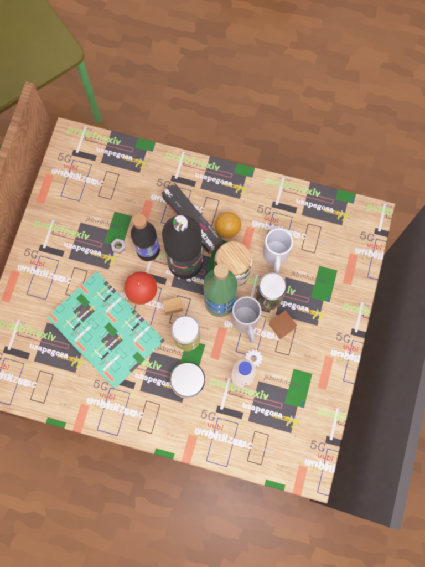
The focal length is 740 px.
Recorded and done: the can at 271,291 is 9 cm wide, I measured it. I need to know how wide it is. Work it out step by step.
Physical span = 9.0 cm (from the question)
No estimate is needed, so the answer is 9.0 cm.
